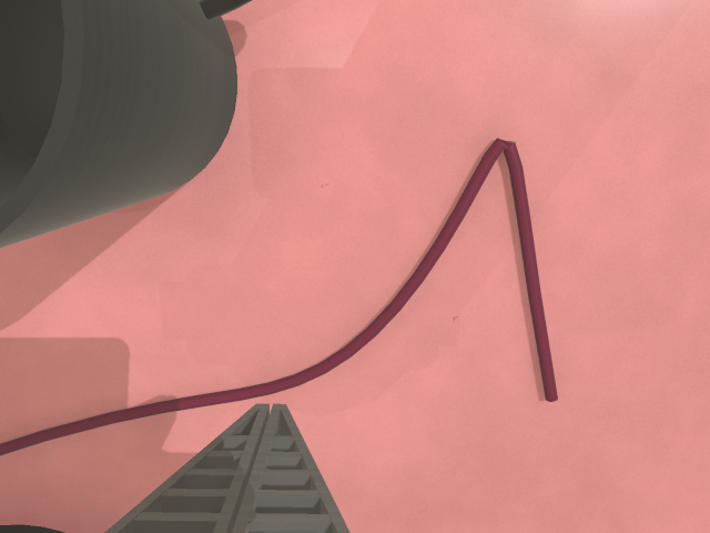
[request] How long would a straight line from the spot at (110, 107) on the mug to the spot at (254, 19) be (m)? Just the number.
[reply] 0.104
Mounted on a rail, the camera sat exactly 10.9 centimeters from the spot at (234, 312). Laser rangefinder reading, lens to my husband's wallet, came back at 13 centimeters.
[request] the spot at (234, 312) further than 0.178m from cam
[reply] No.
